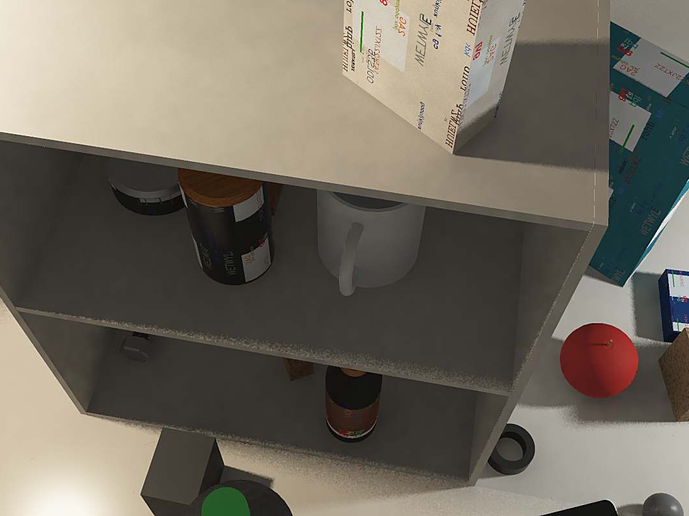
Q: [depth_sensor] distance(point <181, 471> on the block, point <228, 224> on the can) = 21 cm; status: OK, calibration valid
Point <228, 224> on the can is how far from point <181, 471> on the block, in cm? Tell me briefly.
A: You said it's 21 cm.
